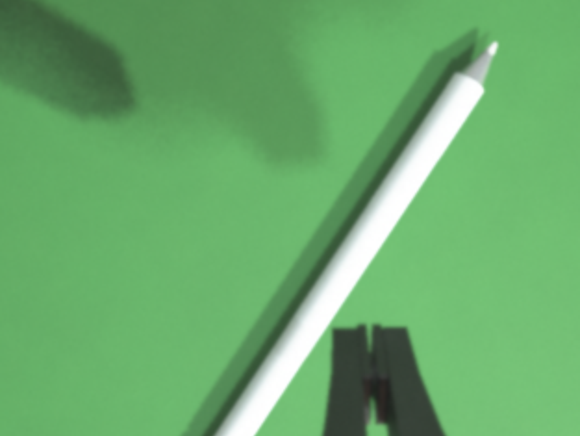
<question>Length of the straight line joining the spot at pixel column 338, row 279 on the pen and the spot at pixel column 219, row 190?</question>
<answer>39 millimetres.</answer>
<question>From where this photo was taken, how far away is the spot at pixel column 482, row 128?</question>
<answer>190 millimetres.</answer>
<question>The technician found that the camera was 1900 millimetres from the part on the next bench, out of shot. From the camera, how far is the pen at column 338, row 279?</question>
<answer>182 millimetres.</answer>
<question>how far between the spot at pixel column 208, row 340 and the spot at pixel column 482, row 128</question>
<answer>95 millimetres.</answer>
